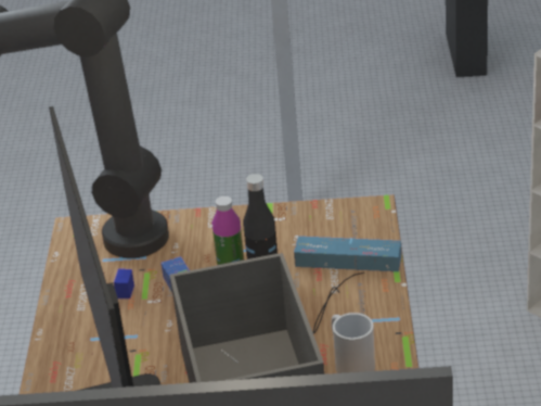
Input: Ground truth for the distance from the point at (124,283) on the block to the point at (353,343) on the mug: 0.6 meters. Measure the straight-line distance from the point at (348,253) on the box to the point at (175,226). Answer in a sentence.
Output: Measured in 3D, the distance from the point at (348,253) on the box to the point at (175,226) is 0.5 meters.
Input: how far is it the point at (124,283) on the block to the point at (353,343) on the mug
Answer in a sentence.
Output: The vector from the point at (124,283) on the block to the point at (353,343) on the mug has a length of 0.6 meters.
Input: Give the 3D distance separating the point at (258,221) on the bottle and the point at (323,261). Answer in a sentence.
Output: The straight-line distance between the point at (258,221) on the bottle and the point at (323,261) is 0.2 meters.
